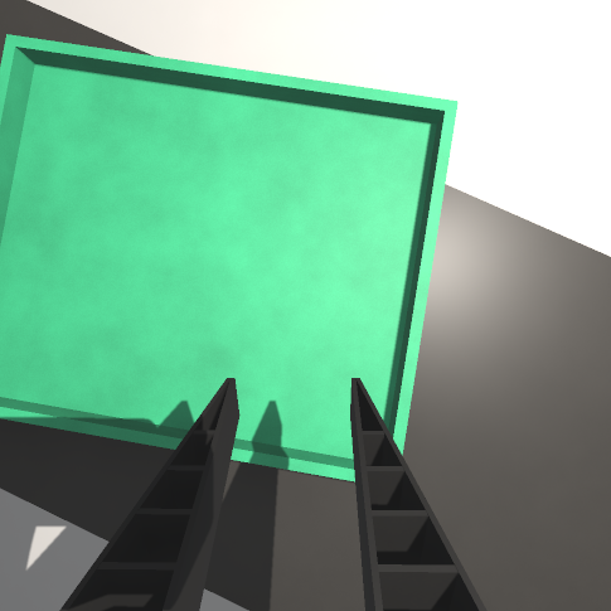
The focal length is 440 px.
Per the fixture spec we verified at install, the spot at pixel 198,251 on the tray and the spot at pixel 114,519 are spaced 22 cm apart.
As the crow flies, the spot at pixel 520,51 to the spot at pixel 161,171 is 30 cm.
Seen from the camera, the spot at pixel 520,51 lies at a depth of 34 cm.
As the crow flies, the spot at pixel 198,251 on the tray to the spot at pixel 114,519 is 22 cm.
